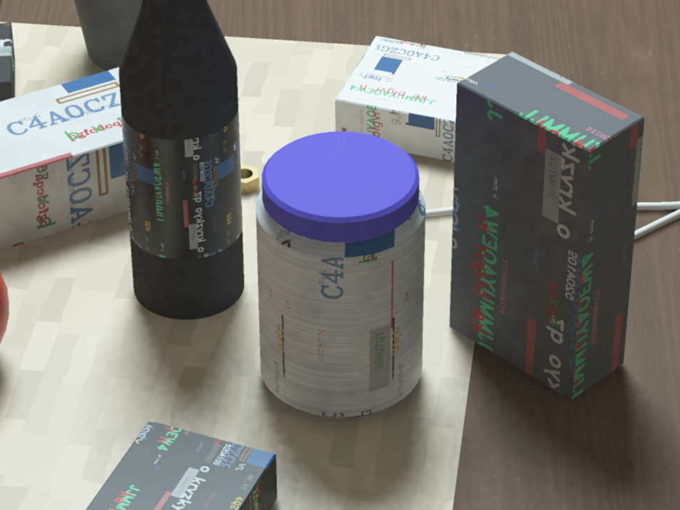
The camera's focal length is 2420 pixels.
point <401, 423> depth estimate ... 1217 millimeters
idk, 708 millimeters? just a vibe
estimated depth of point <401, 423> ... 1217 millimeters
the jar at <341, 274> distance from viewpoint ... 1158 millimeters
